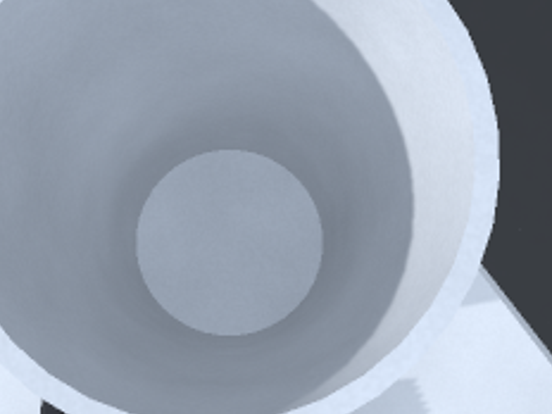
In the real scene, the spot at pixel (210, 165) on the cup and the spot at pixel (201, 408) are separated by 11.2 cm, point to point.
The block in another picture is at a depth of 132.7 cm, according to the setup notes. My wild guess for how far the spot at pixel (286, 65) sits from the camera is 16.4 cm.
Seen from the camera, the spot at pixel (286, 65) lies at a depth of 17.2 cm.
